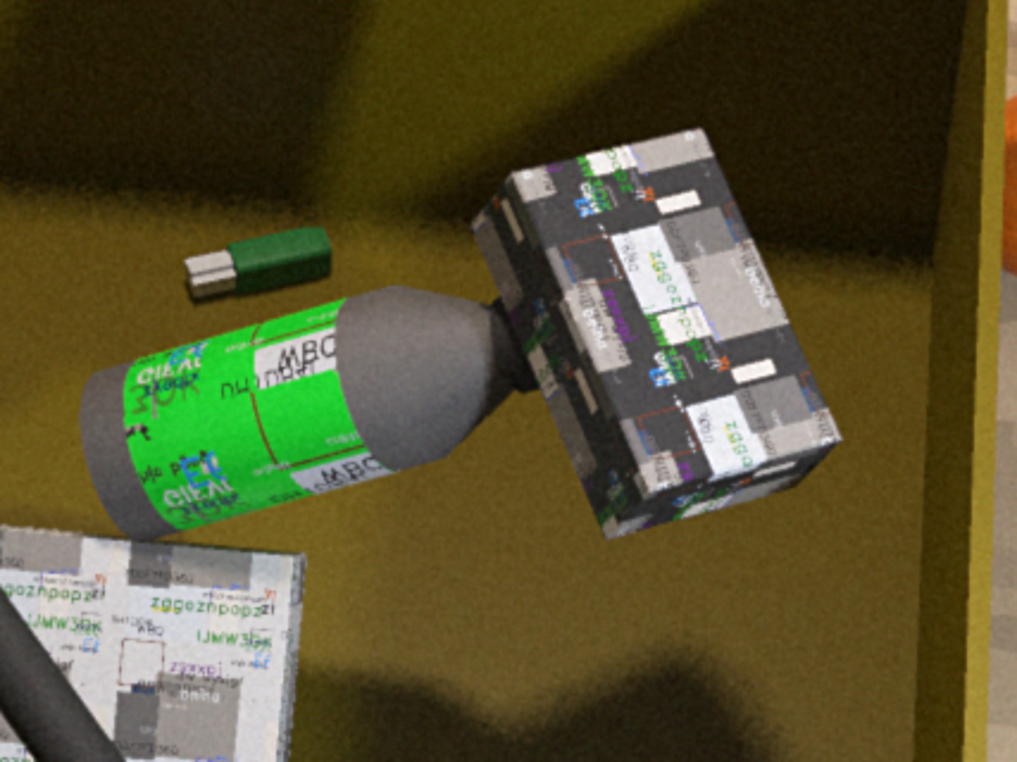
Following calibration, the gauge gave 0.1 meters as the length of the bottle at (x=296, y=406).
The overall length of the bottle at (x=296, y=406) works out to 0.1 meters.
